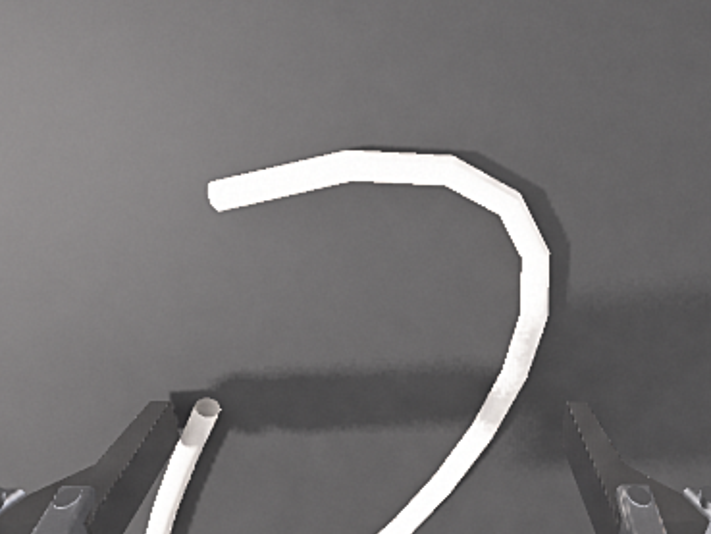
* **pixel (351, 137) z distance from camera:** 3.9 in.
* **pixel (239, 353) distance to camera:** 5 in.
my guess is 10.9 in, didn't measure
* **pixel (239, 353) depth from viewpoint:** 5 in.
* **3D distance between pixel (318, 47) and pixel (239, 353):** 3 in.
